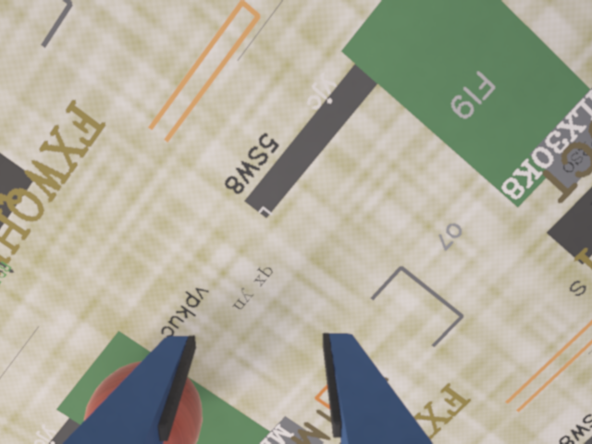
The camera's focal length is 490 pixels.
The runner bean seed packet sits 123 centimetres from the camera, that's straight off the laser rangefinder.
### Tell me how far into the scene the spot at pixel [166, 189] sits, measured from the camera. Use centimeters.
18.4

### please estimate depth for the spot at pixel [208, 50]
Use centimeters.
17.1

